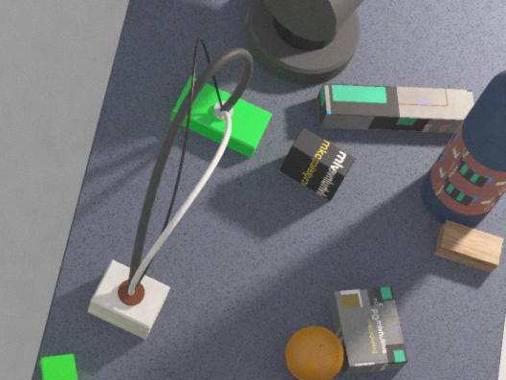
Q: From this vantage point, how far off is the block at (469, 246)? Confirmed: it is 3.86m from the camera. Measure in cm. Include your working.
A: Depth ≈ 386.0 cm (given)
Answer: 386.0 cm
